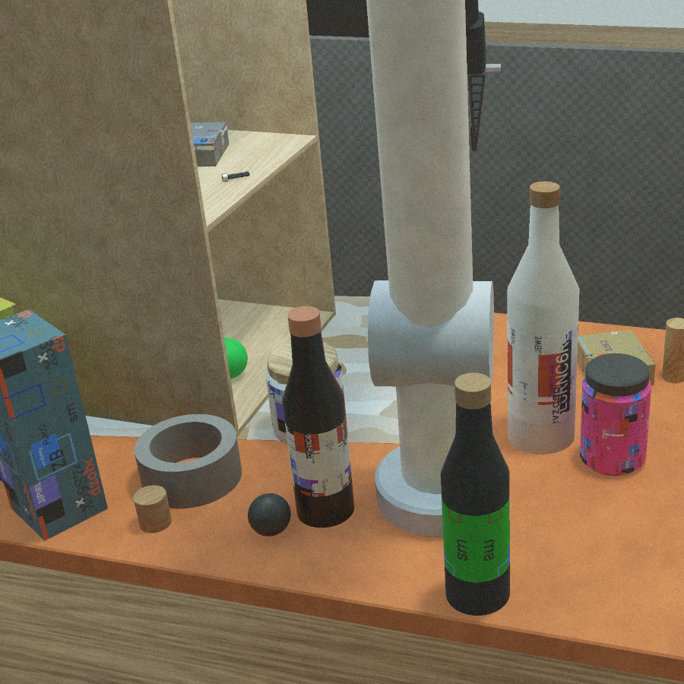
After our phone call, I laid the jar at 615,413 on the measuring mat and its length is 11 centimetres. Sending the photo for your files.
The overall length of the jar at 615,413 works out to 11 centimetres.
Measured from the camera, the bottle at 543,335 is 93 centimetres away.
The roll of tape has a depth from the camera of 99.6 centimetres.
